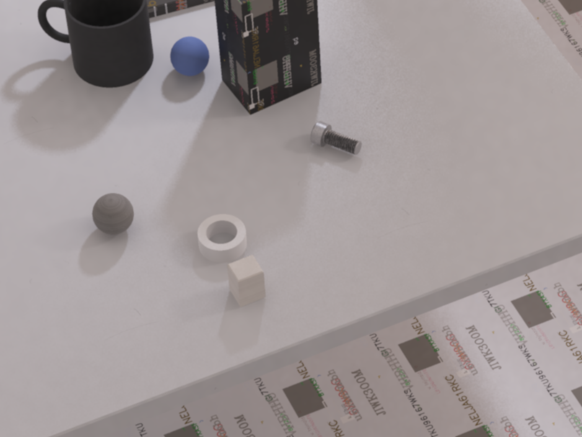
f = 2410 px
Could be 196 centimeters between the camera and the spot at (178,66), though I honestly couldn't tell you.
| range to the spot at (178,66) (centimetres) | 261 |
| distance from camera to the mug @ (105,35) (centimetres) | 257 |
